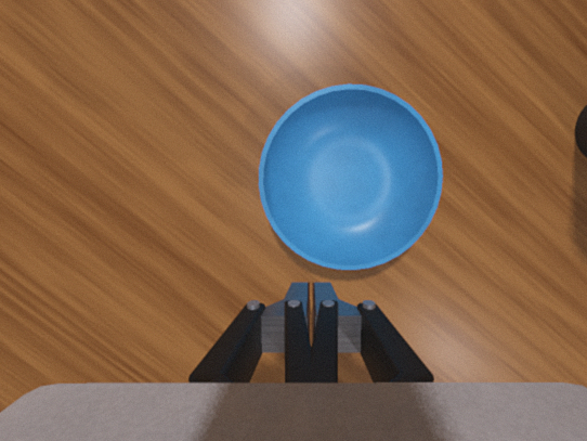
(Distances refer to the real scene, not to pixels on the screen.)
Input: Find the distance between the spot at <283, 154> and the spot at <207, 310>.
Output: 132 mm.
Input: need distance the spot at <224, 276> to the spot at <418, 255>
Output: 148 mm.
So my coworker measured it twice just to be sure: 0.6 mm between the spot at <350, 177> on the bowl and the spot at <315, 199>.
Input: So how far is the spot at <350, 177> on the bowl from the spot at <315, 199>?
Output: About 30 mm, going by the photo. Is 0.6 mm a typo?
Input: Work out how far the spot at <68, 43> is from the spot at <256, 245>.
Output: 189 mm.
